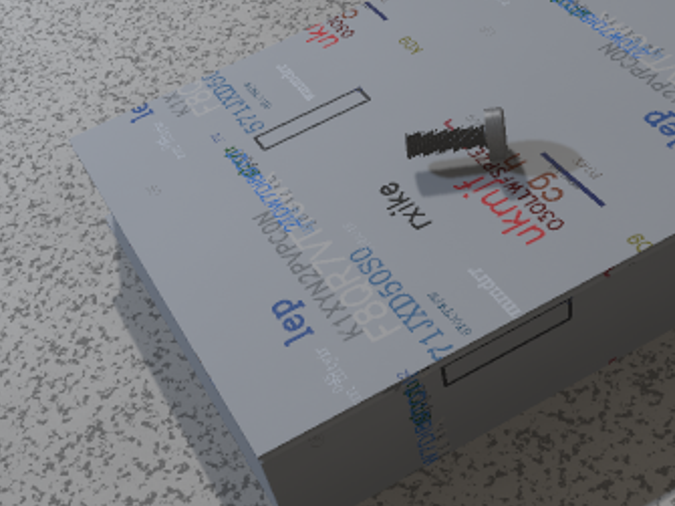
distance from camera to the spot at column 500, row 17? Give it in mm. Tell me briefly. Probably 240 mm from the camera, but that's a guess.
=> Roughly 282 mm from the viewpoint.
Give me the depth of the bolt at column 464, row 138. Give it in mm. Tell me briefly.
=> Approximately 239 mm.
